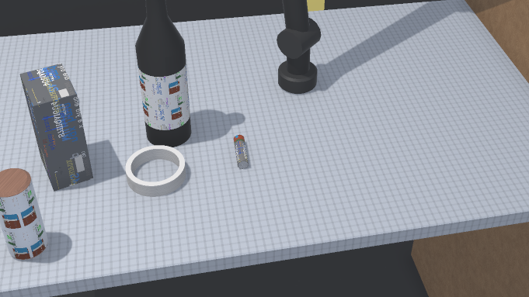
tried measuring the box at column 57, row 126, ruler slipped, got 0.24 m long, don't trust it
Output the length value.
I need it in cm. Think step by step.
Depth ≈ 108.6 cm
Edge pixels: (44, 67), (73, 185)
Size in the image = √((73 - 44)² + (185 - 67)²) = 122 px
Focal length ≈ 710 px
True size = depth × size in the image / focal length = 108.6 × 122 / 710 = 18.7 cm
